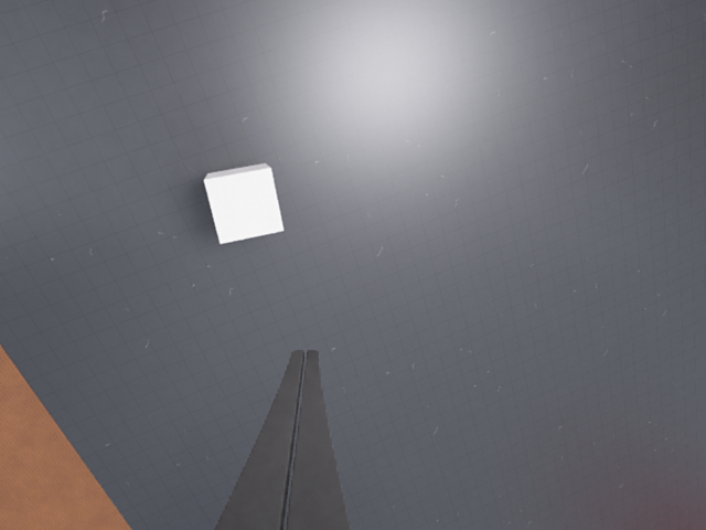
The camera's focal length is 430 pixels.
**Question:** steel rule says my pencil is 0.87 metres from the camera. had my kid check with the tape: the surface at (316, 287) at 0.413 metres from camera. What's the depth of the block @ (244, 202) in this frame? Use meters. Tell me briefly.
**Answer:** The z-distance from the camera to the block @ (244, 202) is 0.318 metres.

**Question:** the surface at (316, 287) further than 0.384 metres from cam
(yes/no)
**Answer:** yes

